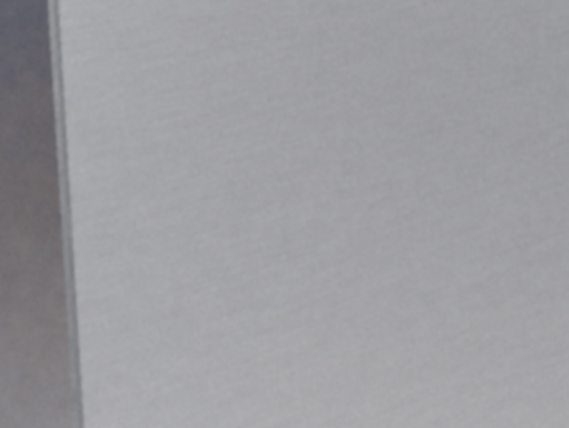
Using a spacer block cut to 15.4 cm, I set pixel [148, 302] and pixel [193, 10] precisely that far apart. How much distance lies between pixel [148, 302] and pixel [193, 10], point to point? 15.4 cm.
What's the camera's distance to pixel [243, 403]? About 103.5 cm.
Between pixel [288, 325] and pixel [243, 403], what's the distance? About 5.3 cm.
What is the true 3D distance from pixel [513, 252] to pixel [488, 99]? About 10.8 cm.
